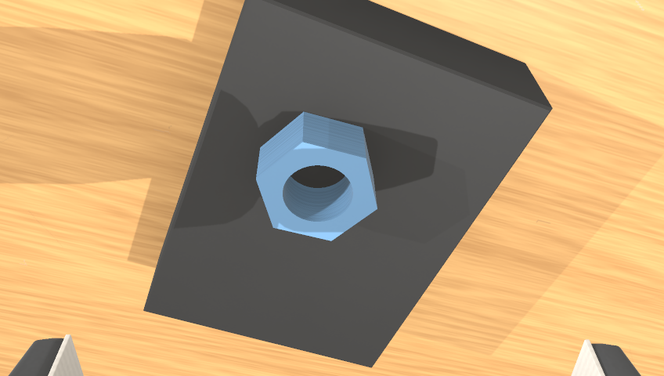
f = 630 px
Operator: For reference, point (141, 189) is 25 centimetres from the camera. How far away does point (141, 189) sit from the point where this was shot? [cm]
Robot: 25
